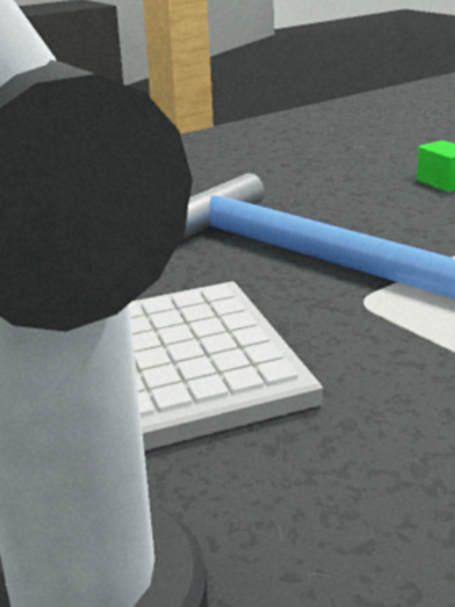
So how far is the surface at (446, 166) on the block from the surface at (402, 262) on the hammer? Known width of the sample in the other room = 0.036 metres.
About 0.197 metres.
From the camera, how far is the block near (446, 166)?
About 0.682 metres.
